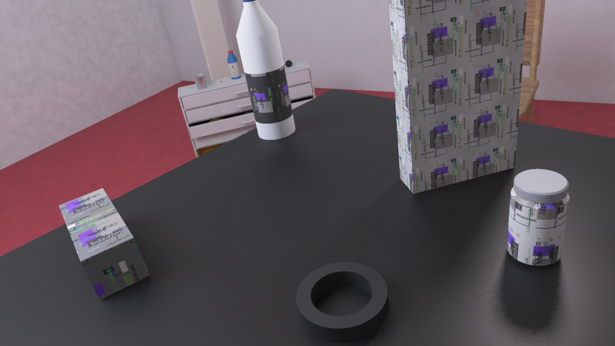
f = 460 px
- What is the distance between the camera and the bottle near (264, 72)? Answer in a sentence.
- Relative to the camera, the bottle near (264, 72) sits at a depth of 97.4cm.
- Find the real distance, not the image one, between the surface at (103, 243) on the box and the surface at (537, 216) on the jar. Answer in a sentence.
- The direct distance between the surface at (103, 243) on the box and the surface at (537, 216) on the jar works out to 57.2cm.
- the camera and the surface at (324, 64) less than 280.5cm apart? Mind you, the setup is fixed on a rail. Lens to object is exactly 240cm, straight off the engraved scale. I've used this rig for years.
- Yes.
